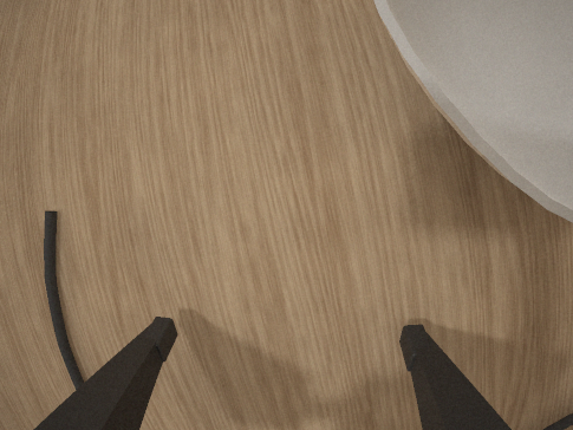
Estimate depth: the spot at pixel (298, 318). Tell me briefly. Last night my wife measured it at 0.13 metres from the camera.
The range from the camera to the spot at pixel (298, 318) is 0.13 metres.
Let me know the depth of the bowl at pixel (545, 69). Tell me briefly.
The bowl at pixel (545, 69) has a depth from the camera of 0.102 metres.
